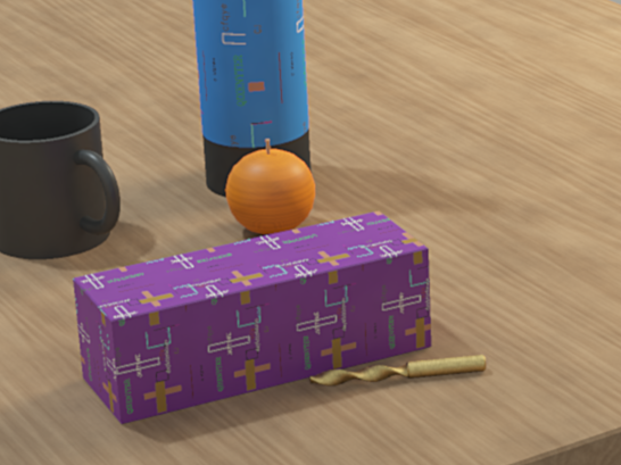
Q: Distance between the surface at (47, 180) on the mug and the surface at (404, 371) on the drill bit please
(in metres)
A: approx. 0.31 metres
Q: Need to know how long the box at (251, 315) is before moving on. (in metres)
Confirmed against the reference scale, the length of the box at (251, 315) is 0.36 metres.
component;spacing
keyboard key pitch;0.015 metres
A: 0.36 metres
